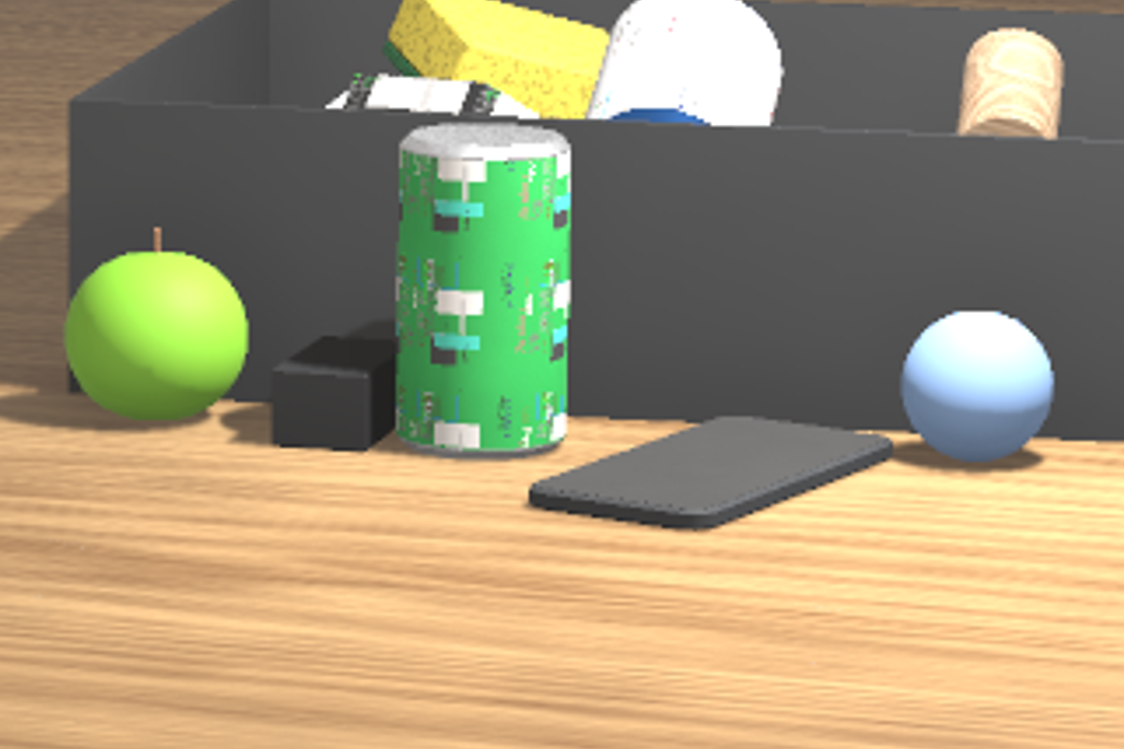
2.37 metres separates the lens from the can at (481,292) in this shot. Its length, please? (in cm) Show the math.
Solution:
Distance from the camera = 237.0 cm (your figure)
Edges: (479, 456), (486, 124)
Size in the image = √((486 − 479)² + (456 − 124)²) = 332 px
Focal length ≈ 5170 px
Real size = distance from the camera × size in the image / focal length = 237.0 × 332 / 5170 = 15.2 cm
